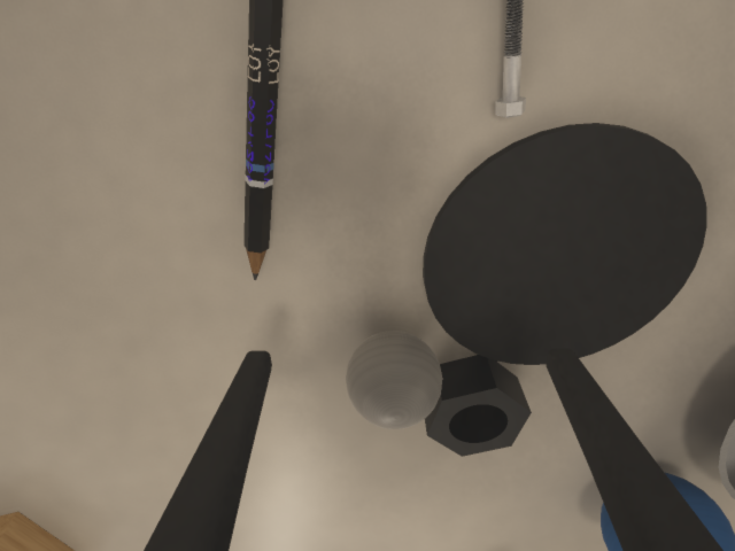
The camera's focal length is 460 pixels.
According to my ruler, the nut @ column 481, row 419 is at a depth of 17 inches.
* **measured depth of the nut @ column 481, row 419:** 17 inches
